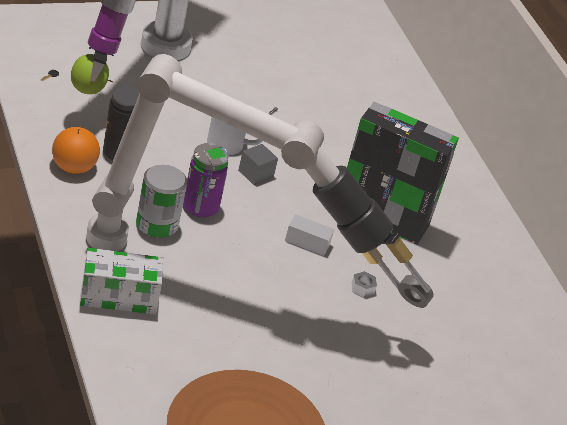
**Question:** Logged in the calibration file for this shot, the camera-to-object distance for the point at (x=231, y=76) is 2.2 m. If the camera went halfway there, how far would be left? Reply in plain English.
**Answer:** It works out to 1.1 m.

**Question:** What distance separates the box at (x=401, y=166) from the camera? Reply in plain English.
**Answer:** The camera is 1.93 m from the box at (x=401, y=166).

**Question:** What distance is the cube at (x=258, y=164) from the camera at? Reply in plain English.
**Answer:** The depth is 2 m.

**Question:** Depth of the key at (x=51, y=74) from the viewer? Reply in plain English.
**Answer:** 2.12 m from the camera.

